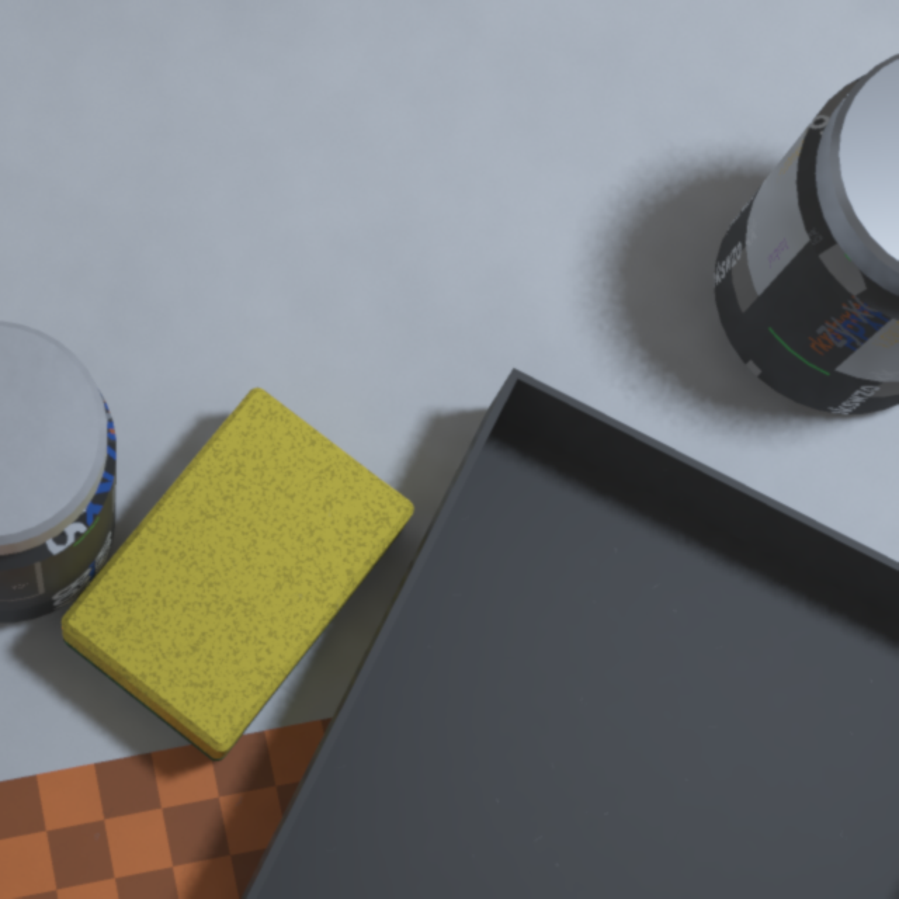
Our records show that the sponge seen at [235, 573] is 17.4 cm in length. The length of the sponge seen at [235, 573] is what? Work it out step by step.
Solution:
True size = 17.4 cm (given)
No estimate is needed, so the answer is 17.4 cm.
